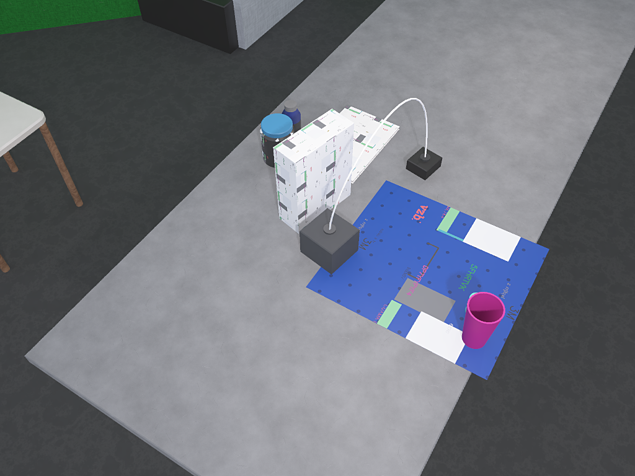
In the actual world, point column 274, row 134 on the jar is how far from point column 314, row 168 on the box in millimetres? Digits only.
199
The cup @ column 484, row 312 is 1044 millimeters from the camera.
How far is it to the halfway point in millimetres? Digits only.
522
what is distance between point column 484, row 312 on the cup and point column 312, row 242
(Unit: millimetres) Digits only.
334
